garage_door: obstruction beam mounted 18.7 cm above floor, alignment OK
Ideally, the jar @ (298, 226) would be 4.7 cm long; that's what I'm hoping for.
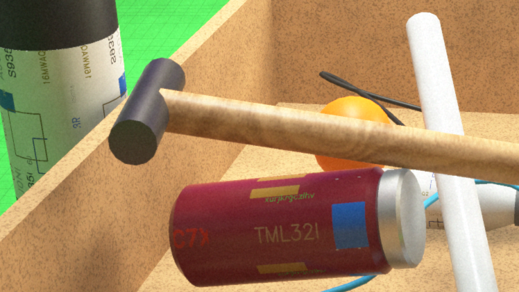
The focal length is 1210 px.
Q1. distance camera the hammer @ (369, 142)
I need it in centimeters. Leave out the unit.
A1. 70.7

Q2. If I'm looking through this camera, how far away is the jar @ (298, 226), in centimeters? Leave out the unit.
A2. 71

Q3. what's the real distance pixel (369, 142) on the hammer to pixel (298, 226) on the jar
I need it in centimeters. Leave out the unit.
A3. 6.5

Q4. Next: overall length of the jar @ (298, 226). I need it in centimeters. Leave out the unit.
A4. 15.6

